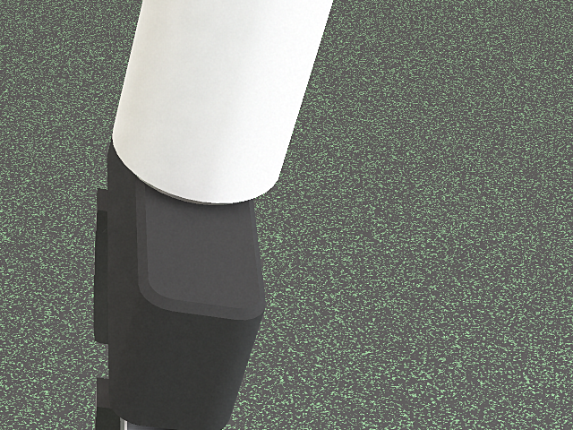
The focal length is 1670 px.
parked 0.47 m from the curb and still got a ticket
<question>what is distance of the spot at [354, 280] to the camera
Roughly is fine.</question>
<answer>1.44 m</answer>
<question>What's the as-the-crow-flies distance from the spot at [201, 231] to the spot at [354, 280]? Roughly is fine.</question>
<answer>1.04 m</answer>
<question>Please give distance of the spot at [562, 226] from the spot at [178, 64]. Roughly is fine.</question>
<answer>1.2 m</answer>
